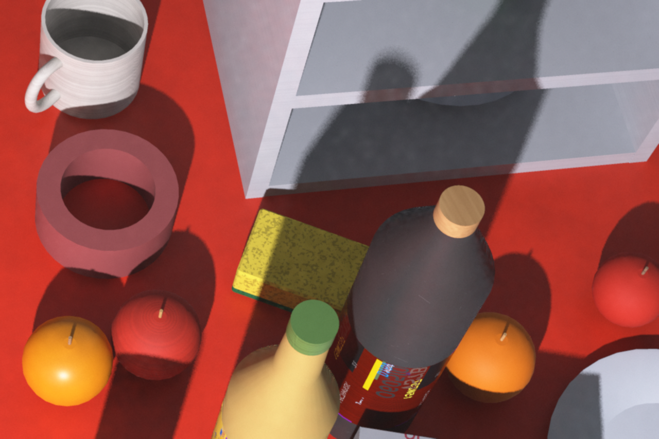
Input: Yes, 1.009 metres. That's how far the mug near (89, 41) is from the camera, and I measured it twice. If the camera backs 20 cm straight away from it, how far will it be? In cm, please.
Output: 120.9 cm
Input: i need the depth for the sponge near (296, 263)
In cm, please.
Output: 93.2 cm
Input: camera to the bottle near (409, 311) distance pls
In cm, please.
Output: 76.4 cm
